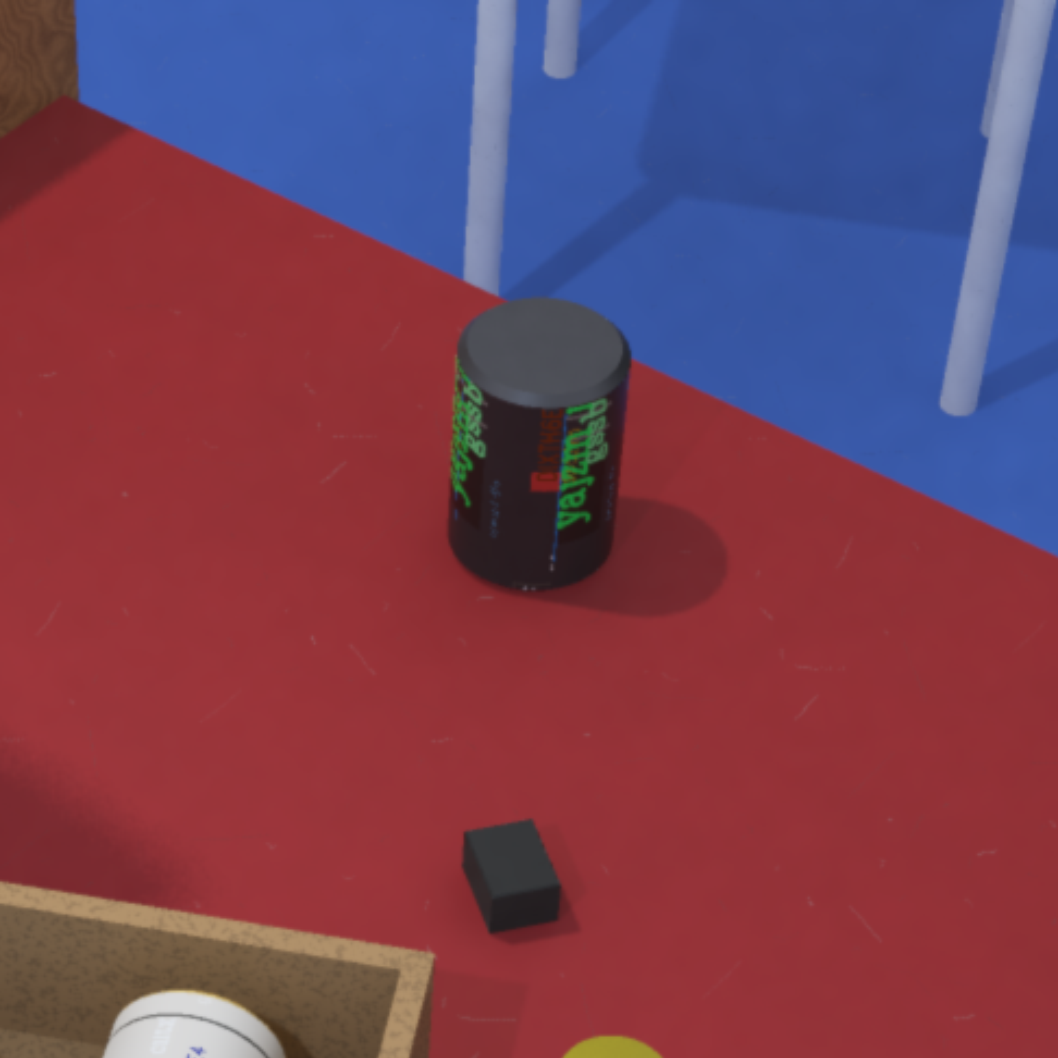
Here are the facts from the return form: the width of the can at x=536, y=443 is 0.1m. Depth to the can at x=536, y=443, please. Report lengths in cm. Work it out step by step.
Actual size = 10.0 cm (as stated)
Edge pixels: (453, 435), (622, 452)
Size in the image = sqrt((622 - 453)^2 + (452 - 435)^2) = 170 px
Focal length ≈ 3360 px
Depth = focal length * actual size / size in the image = 3360 * 10.0 / 170 = 197.6 cm
